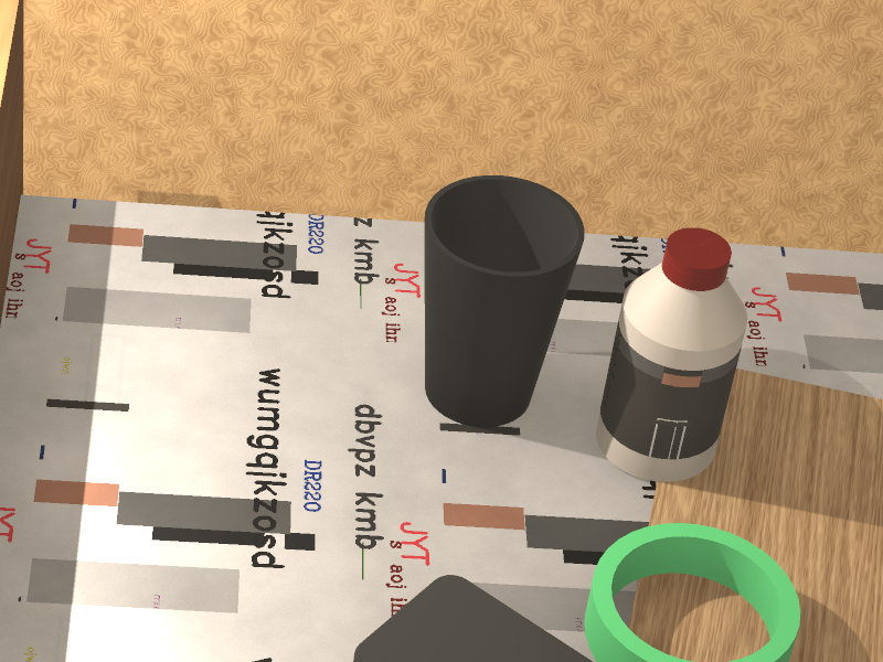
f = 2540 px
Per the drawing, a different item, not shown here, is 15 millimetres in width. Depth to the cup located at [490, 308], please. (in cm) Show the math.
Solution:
Real size ≈ 6.5 cm
Opposite edges: (425, 301), (563, 301)
Apparent size = 563 - 425 = 138 px
Distance = focal length · real size / apparent size = 2540 · 6.5 / 138 = 119.6 cm
